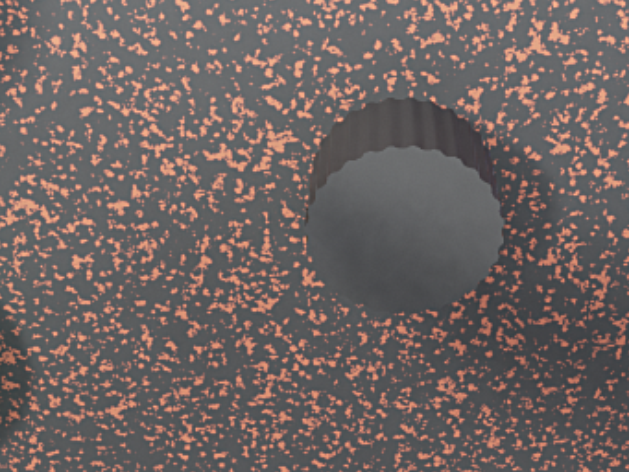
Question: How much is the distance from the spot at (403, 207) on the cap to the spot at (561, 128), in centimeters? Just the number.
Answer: 3.8

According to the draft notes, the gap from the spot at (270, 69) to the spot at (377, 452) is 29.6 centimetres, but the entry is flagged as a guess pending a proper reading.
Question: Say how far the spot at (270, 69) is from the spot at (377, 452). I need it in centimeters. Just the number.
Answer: 10

